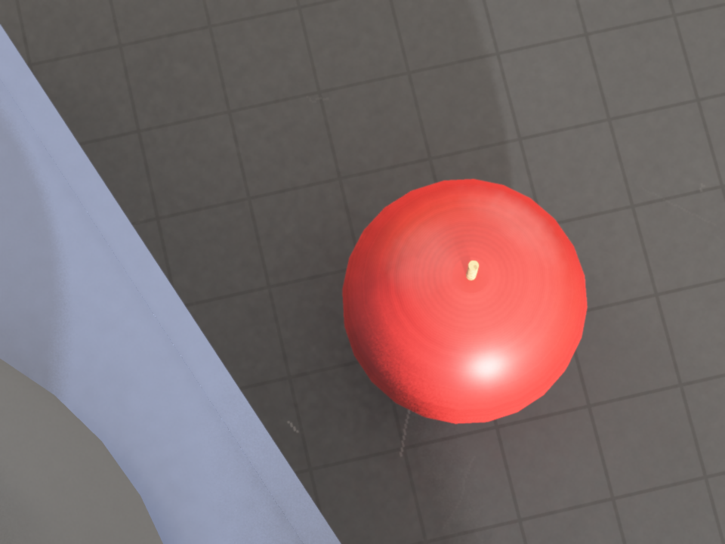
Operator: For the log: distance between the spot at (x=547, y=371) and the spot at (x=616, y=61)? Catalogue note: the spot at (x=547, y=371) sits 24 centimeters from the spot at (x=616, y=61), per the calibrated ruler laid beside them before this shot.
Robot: 24 centimeters
